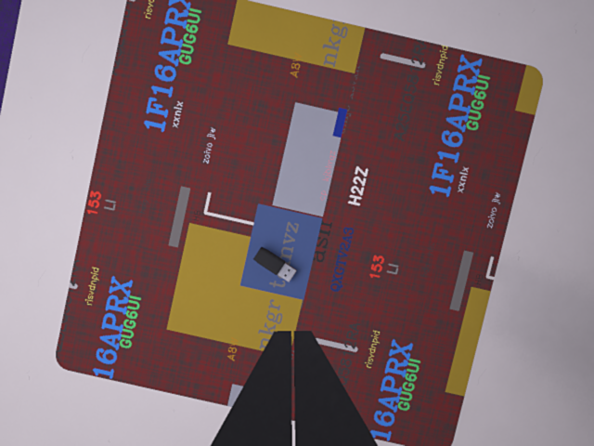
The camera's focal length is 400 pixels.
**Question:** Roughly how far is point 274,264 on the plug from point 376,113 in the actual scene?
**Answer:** That's roughly 15.5 cm.

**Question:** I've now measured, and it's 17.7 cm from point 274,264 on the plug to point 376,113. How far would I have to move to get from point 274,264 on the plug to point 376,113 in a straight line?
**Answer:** Using the given value, 17.7 cm.

